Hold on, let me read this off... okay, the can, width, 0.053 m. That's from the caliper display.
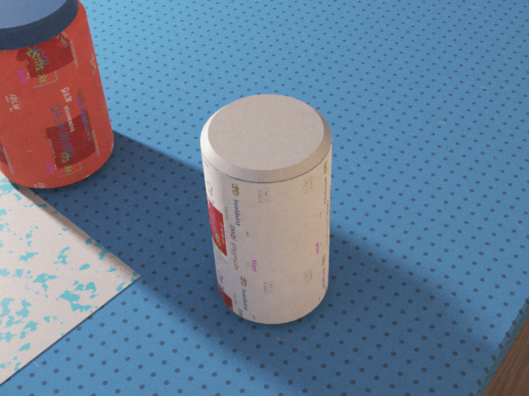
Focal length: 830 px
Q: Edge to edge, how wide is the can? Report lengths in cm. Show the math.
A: Physical size = 5.3 cm (from the question)
There's nothing to calculate: the width is 5.3 cm.
